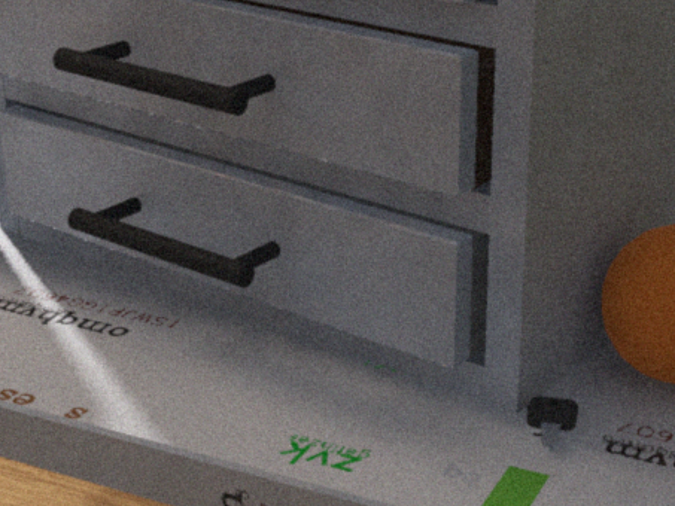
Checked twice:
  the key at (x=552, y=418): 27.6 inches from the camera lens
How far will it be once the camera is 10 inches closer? 17.6 inches
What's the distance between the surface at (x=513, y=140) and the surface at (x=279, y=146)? around 5.5 inches
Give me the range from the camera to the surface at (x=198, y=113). around 30.3 inches
